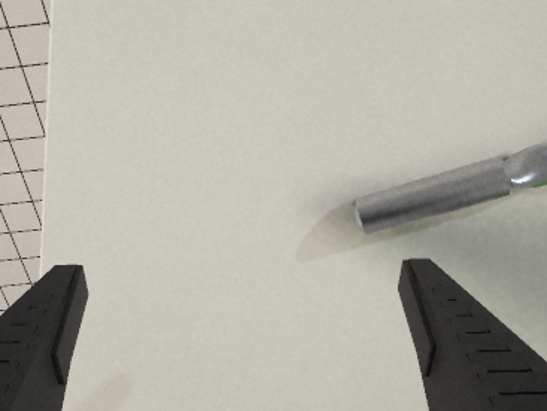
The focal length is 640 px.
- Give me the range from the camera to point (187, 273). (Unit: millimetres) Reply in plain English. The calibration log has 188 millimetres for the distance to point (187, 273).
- The camera sees point (187, 273) at a depth of 188 mm.
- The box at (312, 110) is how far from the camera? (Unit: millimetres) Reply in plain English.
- The depth of the box at (312, 110) is 159 mm.
